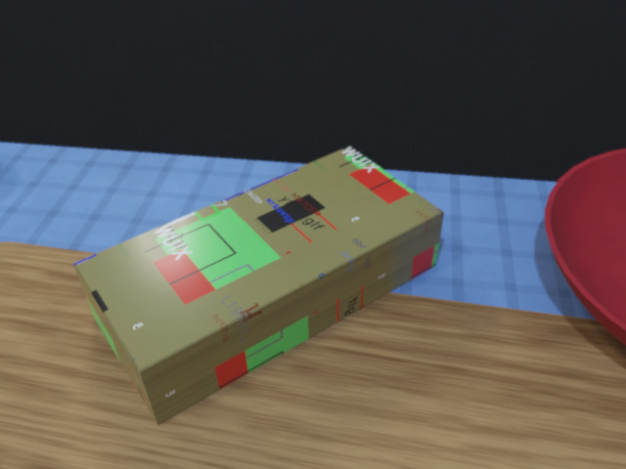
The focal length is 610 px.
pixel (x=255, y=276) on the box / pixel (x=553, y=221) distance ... 6.5 inches
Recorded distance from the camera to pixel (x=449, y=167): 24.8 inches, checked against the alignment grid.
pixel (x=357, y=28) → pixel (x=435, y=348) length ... 13.3 inches
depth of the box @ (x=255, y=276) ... 11.7 inches
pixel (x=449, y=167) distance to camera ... 24.8 inches
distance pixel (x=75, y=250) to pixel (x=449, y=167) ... 15.4 inches
